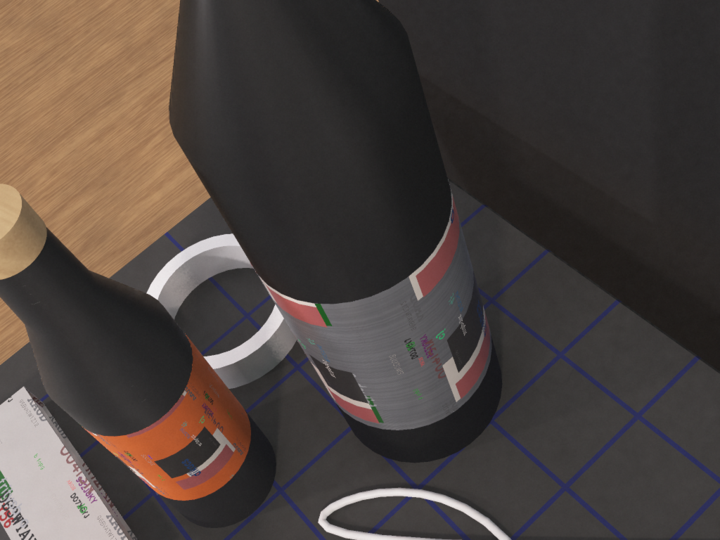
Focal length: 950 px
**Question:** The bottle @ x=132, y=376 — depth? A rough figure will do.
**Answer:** 38 centimeters.

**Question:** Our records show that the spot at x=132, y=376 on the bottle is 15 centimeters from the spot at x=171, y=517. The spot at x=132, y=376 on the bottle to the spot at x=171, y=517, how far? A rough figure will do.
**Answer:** 15 centimeters.

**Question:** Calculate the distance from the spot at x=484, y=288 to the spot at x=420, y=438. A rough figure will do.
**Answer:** 11 centimeters.

